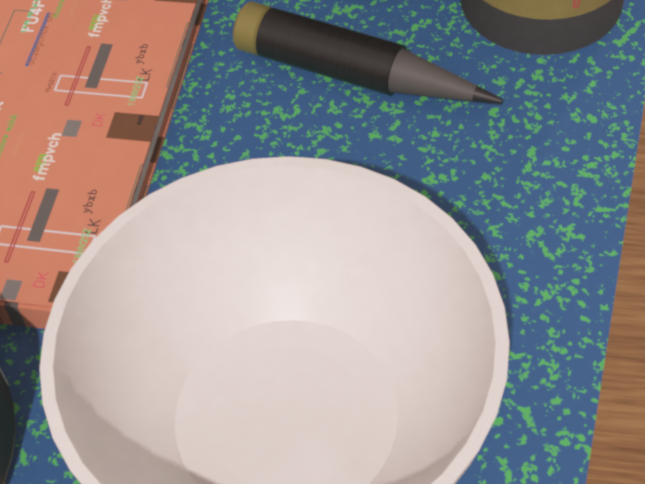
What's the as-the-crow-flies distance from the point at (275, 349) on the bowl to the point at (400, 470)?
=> 0.049 m
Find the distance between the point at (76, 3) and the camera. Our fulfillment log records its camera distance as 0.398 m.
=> 0.398 m
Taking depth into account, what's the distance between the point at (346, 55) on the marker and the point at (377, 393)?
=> 0.109 m
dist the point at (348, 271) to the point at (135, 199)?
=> 0.073 m
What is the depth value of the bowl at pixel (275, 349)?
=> 0.326 m
